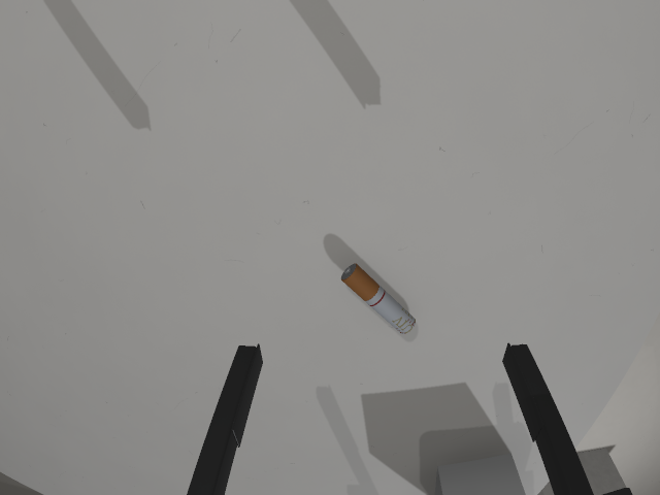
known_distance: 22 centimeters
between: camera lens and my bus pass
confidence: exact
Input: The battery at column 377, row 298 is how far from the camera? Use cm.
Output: Close to 17.7 cm.
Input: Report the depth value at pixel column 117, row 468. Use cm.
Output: Pixel column 117, row 468 sits about 28.8 cm away.
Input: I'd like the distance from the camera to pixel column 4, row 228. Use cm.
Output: The depth is 18.4 cm.
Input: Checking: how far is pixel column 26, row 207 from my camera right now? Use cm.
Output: 17.8 cm or so.
